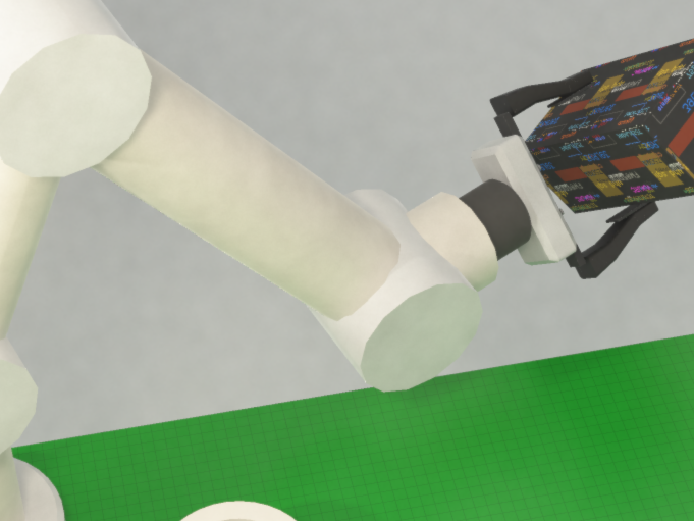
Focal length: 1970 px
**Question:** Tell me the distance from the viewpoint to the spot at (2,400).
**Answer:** Roughly 114.4 centimeters

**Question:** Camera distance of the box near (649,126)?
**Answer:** Roughly 129.3 centimeters

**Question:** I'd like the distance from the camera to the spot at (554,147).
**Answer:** Roughly 139.6 centimeters

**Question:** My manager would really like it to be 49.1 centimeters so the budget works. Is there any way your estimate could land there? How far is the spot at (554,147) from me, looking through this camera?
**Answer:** Roughly 139.6 centimeters

